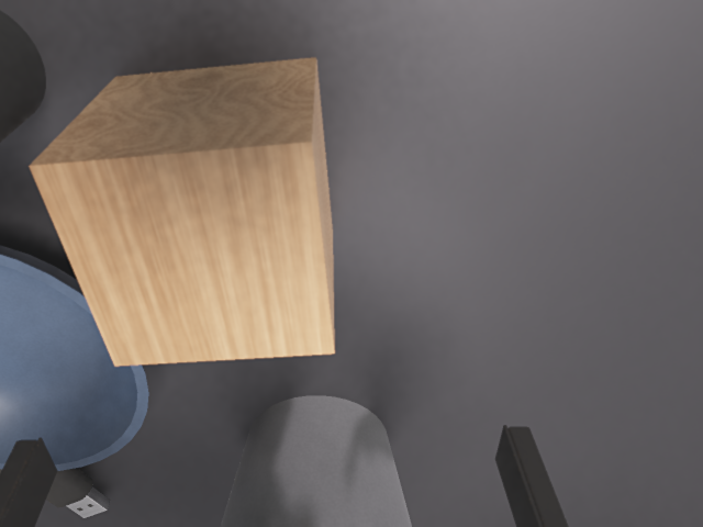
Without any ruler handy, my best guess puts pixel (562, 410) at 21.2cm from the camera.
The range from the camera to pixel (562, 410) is 19.1cm.
